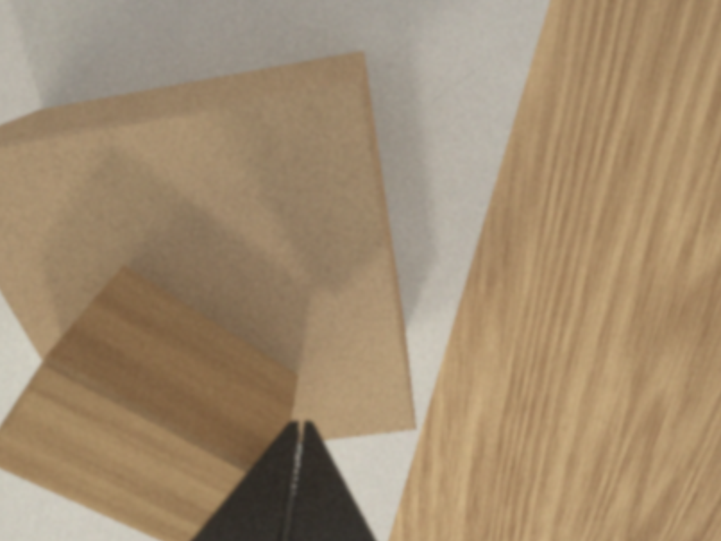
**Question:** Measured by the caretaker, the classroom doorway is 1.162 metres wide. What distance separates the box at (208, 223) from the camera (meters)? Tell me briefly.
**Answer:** Approximately 0.109 metres.

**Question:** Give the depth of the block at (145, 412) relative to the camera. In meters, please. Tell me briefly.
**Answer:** Roughly 0.089 metres.

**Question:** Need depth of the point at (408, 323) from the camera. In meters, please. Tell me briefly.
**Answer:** Depth: 0.175 metres.

